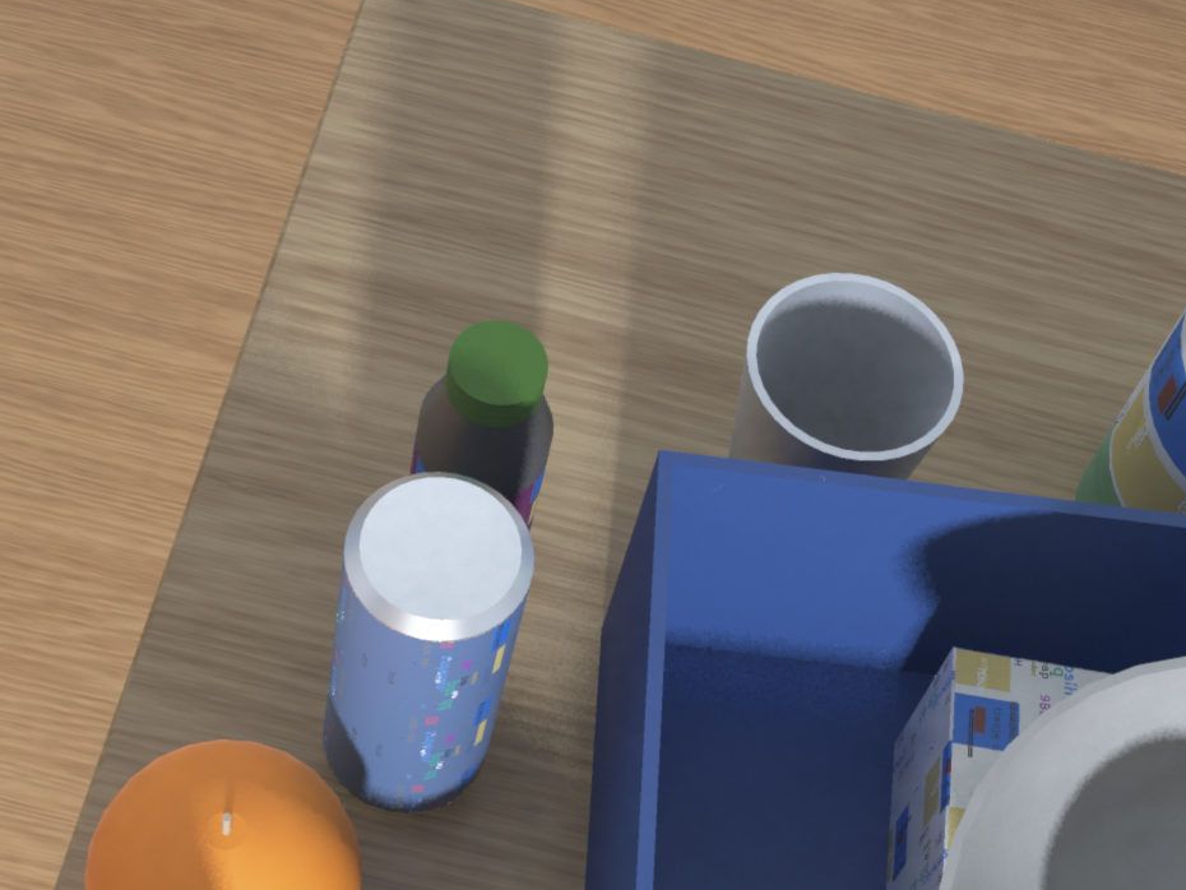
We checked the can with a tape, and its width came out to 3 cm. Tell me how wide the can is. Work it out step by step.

Real span ≈ 3.0 cm (given)
No estimate is needed, so the answer is 3.0 cm.
